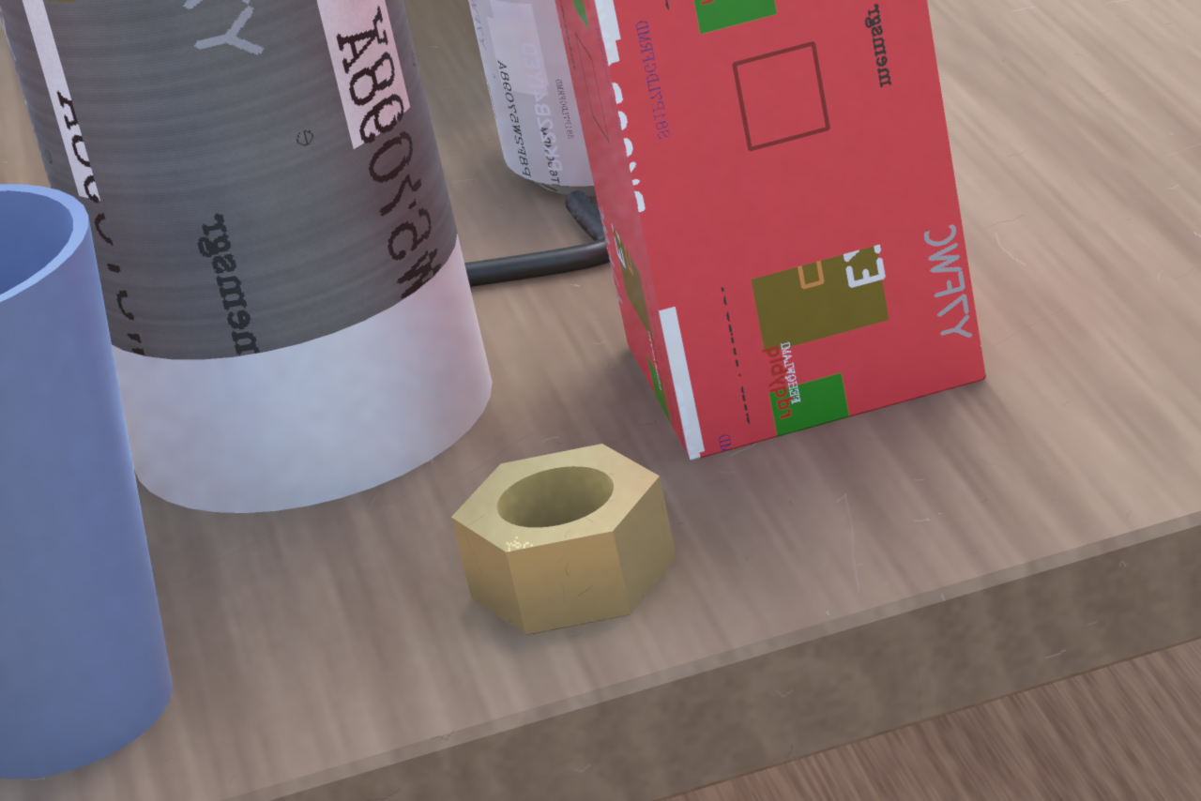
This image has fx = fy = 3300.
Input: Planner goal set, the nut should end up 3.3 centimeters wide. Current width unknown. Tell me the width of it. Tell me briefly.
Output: 4.4 centimeters or so.
